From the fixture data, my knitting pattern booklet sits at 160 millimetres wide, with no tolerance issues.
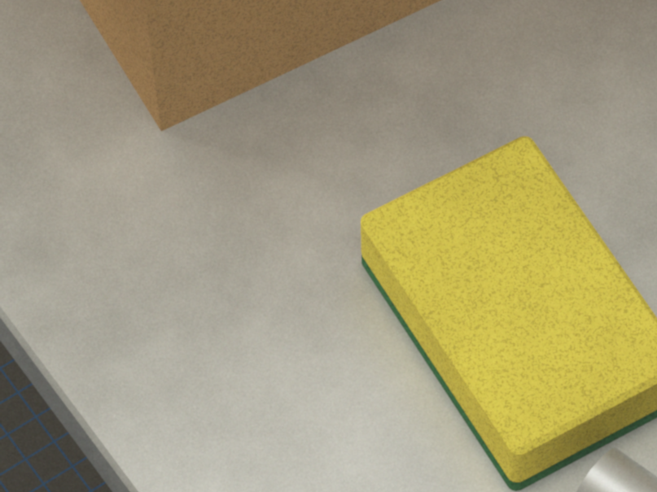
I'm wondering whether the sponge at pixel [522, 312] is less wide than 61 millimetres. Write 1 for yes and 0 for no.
0
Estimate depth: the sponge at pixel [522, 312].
About 1088 millimetres.
